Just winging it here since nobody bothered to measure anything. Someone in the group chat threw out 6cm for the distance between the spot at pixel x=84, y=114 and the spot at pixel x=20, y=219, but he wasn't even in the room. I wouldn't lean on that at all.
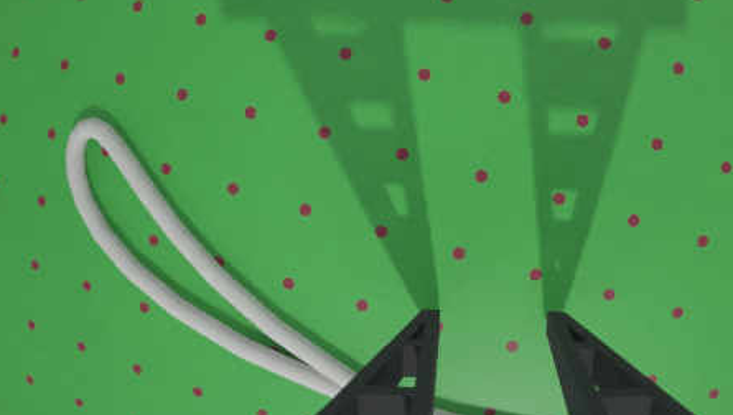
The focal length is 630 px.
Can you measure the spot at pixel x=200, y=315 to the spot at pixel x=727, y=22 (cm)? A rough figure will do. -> Around 17cm.
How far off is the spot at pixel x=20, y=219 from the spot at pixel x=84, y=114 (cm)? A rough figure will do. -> Around 4cm.
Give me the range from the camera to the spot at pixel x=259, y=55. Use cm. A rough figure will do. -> Around 16cm.
